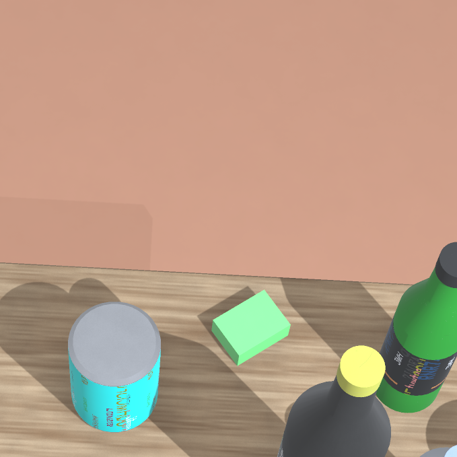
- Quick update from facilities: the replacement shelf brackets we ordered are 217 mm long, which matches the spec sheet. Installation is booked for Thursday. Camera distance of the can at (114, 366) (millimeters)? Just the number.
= 1183
